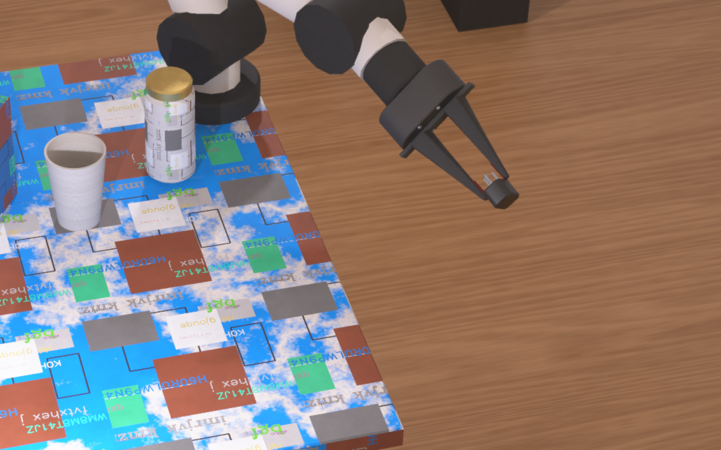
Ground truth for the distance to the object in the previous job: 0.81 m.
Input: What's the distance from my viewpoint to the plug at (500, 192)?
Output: about 2.69 m
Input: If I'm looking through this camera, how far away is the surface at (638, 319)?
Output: about 4.08 m
